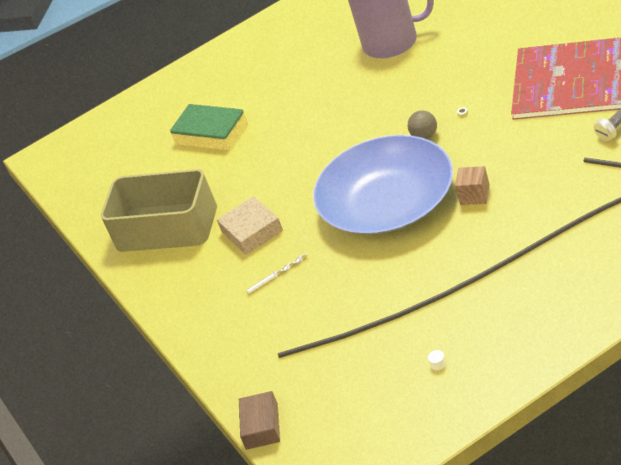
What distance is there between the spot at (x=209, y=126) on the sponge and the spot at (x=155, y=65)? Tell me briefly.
Straight line: 1.43 meters.

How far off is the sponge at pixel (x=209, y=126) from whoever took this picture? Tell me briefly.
The camera is 2.16 meters from the sponge at pixel (x=209, y=126).

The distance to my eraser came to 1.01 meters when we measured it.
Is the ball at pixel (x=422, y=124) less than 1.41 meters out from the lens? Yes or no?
No

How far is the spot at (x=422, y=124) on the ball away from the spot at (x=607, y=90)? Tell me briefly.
approx 0.24 meters

